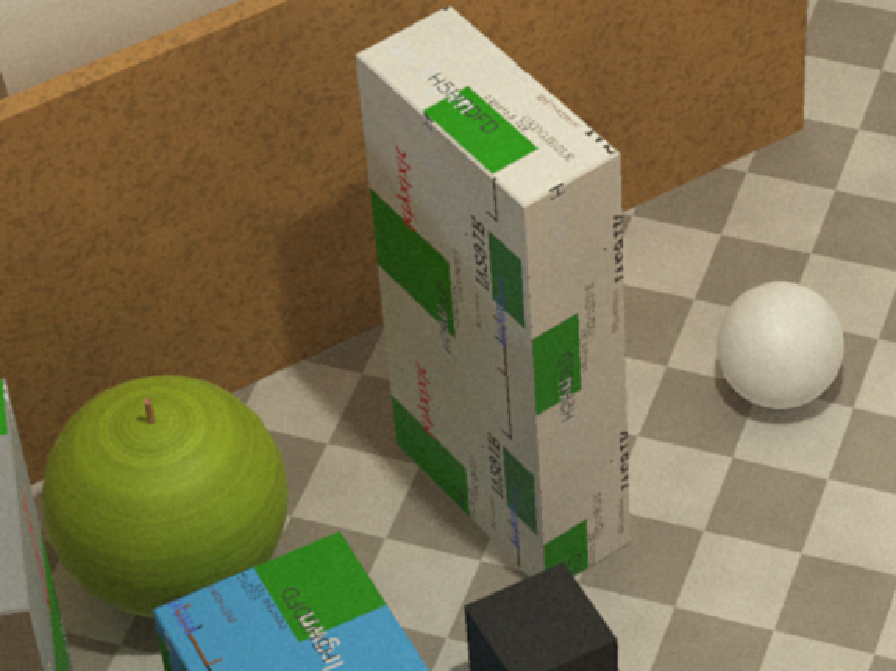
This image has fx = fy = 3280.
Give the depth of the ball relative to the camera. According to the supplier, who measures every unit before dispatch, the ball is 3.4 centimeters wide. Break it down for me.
True size = 3.4 cm (from the question)
Edge pixels: (717, 345), (843, 345)
Size in the image = 843 − 717 = 126 px
Depth = focal length × true size ÷ size in the image = 3280 × 3.4 ÷ 126 = 88.5 cm
